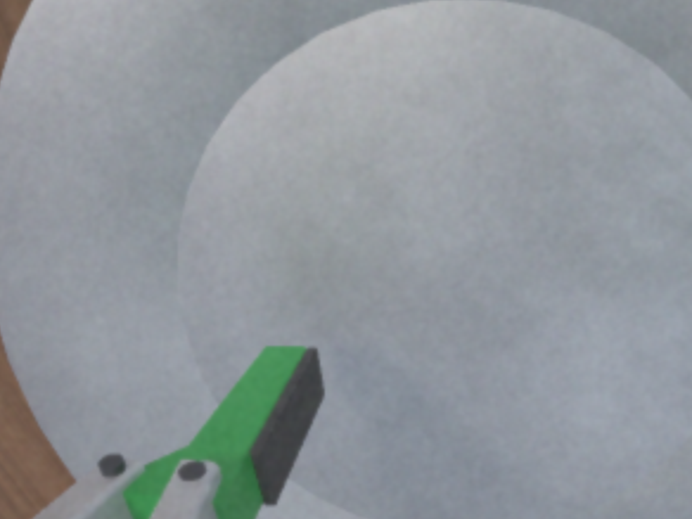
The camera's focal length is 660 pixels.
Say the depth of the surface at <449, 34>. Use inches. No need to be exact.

5

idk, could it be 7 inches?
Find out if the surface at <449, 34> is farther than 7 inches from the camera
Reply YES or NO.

NO

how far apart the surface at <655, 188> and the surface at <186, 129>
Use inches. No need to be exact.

4

